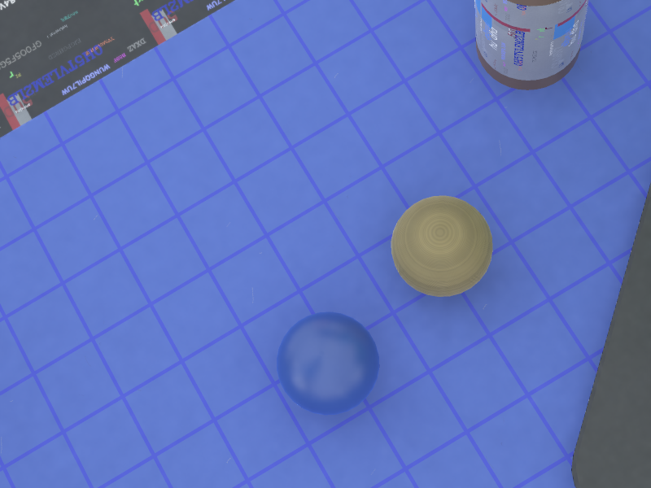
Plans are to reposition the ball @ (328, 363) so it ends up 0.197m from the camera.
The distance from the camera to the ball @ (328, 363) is 0.663m.
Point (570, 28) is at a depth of 0.683m.
